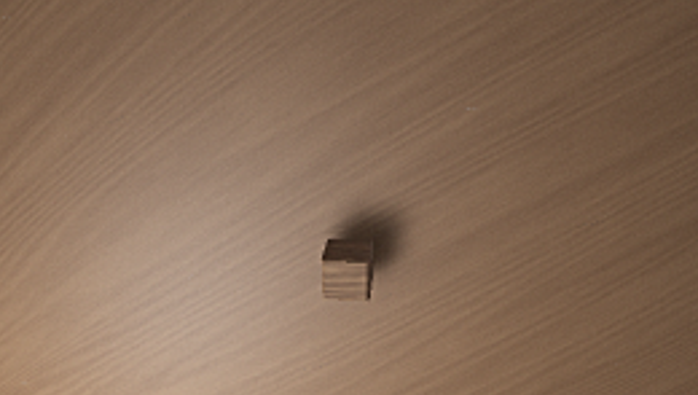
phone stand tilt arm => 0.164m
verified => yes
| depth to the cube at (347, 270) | 0.416m |
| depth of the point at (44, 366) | 0.531m |
